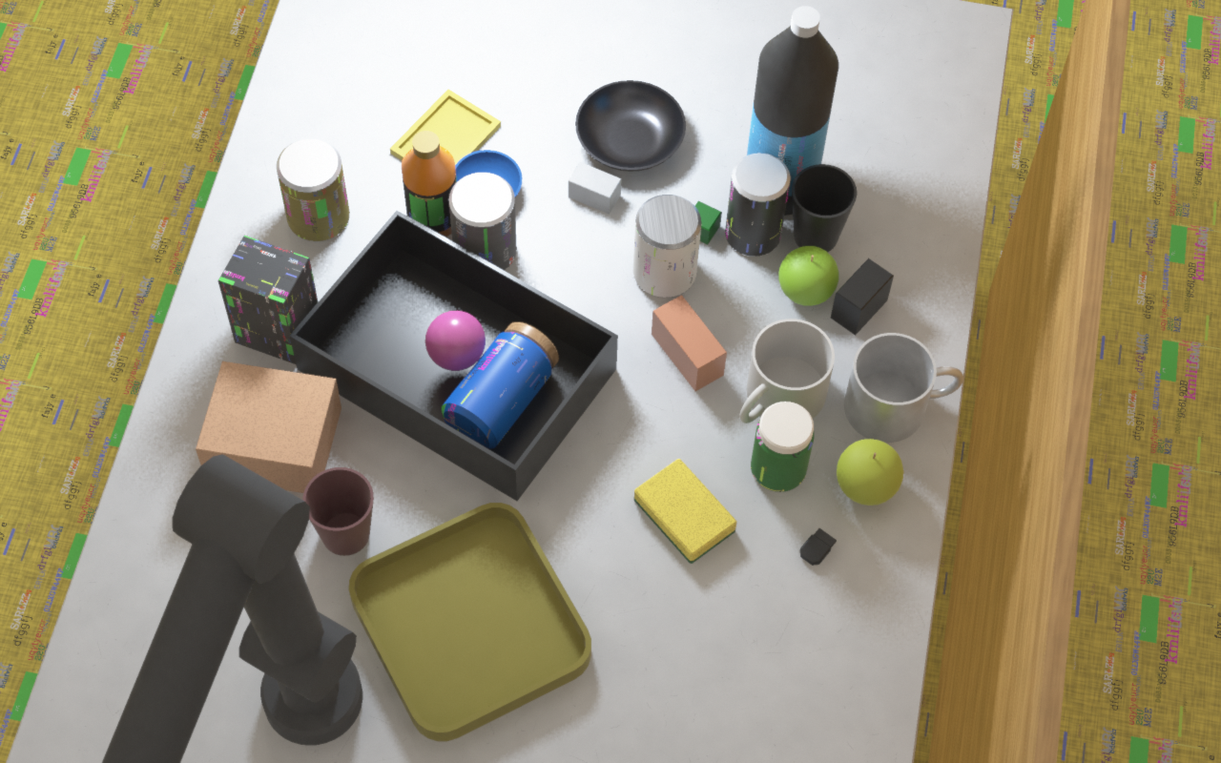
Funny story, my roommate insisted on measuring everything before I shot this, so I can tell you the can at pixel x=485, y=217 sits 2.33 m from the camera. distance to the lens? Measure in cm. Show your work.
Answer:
Distance from the camera = 233.0 cm (given)
Answer: 233.0 cm
